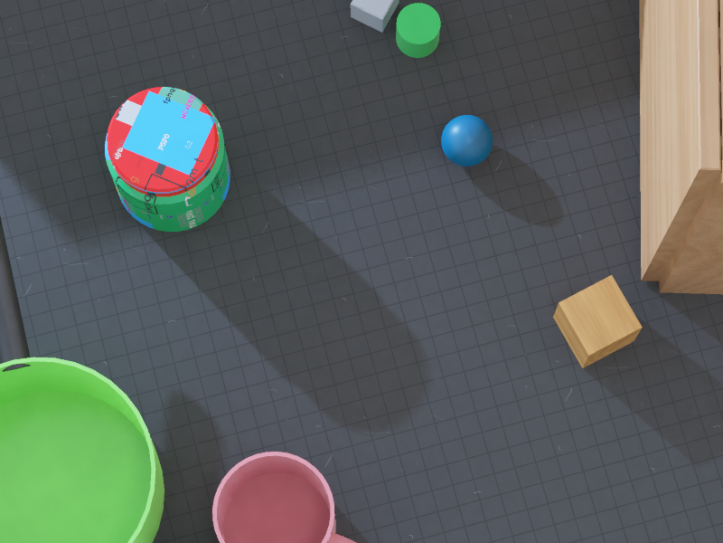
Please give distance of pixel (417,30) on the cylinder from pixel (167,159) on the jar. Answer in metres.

0.24

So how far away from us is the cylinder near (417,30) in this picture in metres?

1.6

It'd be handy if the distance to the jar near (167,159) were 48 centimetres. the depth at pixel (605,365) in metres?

1.56

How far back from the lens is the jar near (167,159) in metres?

1.5

